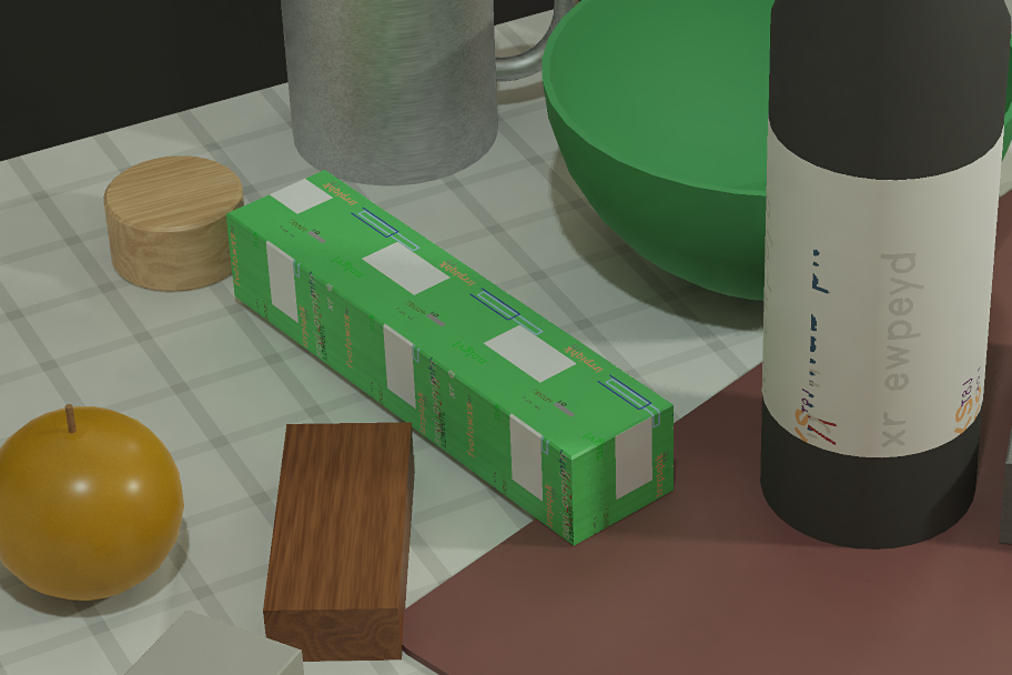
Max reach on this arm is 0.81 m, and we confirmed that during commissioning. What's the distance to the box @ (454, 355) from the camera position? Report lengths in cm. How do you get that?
Actual size: about 5.8 cm
Opposite edges: (401, 417), (497, 287)
Apparent size = sqrt((497 - 401)^2 + (417 - 287)^2) = 162 px
Focal length: about 3030 px
Distance = focal length * actual size / apparent size = 3030 * 5.8 / 162 = 108.5 cm
